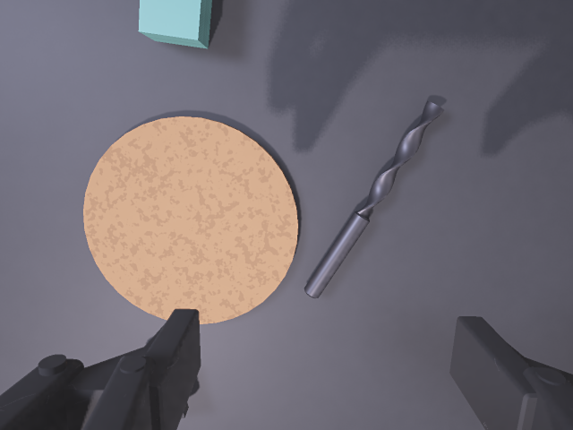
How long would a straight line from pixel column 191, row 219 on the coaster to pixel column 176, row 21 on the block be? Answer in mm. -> 77 mm
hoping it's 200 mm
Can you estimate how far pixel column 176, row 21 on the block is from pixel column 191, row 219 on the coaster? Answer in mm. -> 77 mm
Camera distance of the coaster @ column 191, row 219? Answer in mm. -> 166 mm
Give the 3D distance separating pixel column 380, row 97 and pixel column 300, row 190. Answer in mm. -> 51 mm
